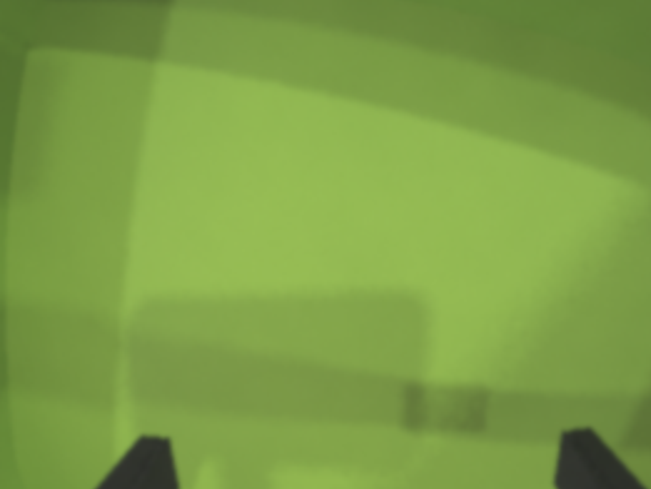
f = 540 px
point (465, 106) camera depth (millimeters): 106
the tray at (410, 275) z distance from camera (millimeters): 116
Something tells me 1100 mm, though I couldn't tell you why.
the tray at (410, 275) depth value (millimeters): 116
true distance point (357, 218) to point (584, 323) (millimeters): 55
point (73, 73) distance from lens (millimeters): 132
